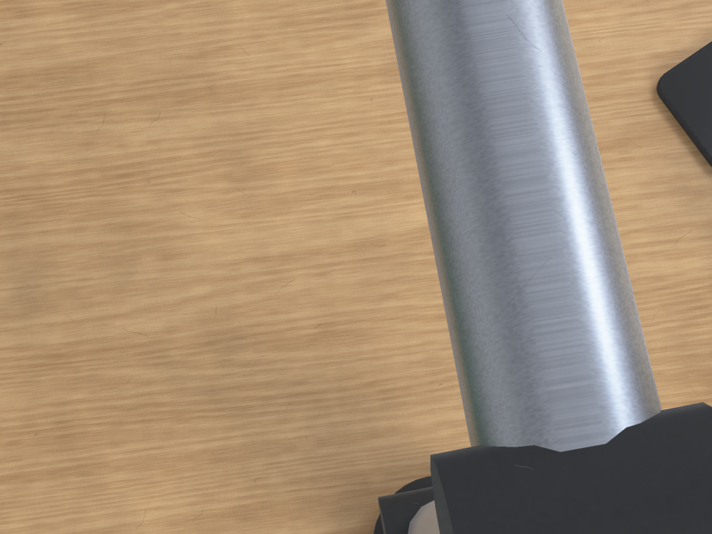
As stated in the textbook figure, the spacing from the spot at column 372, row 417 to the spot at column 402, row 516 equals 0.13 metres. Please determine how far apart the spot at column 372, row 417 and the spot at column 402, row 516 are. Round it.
0.13 metres.

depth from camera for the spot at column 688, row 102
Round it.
Approx. 1.04 metres.

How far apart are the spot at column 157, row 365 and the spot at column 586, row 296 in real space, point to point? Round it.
Approx. 0.66 metres.

